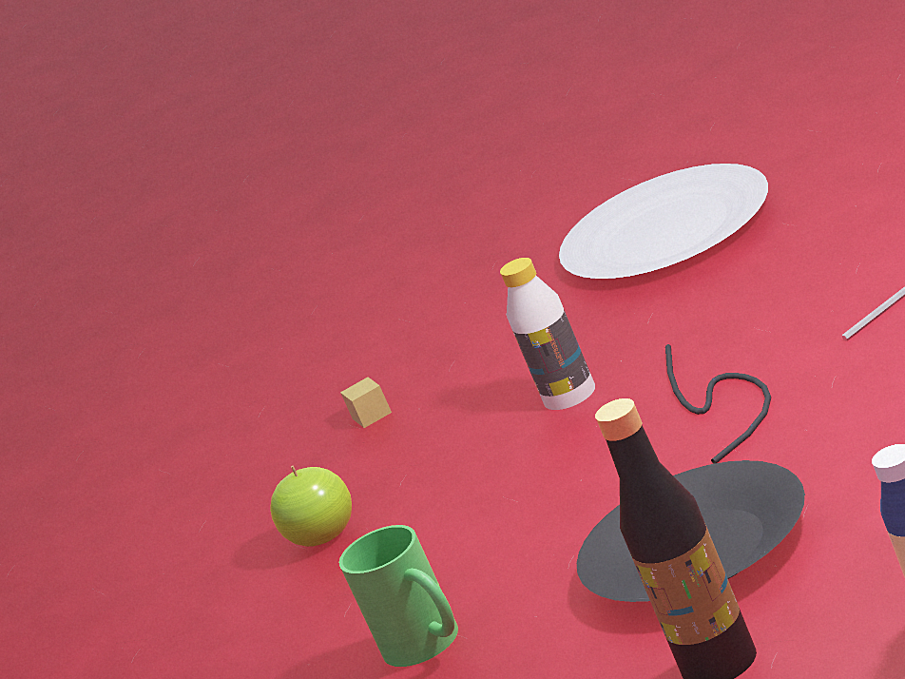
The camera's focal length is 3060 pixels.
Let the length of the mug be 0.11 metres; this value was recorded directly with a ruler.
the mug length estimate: 0.11 metres
